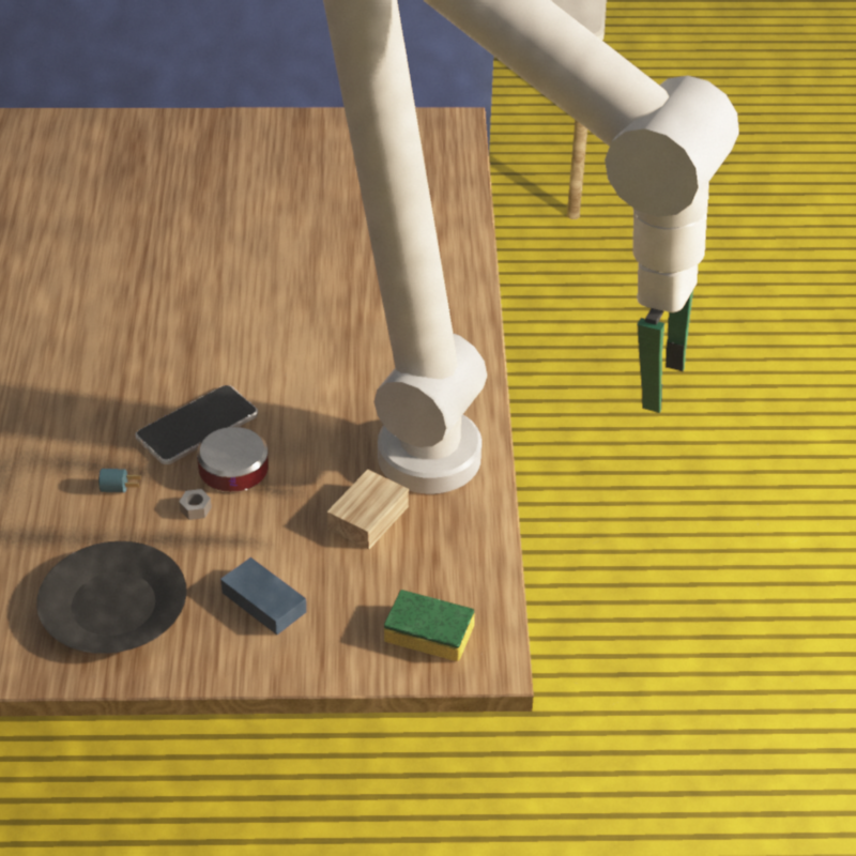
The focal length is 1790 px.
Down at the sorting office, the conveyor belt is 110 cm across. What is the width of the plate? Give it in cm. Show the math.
Depth ≈ 200.2 cm
Opposite edges: (39, 613), (184, 581)
Apparent size = √((184 - 39)² + (613 - 581)²) = 148 px
True size = depth × apparent size / focal length = 200.2 × 148 / 1790 = 16.6 cm
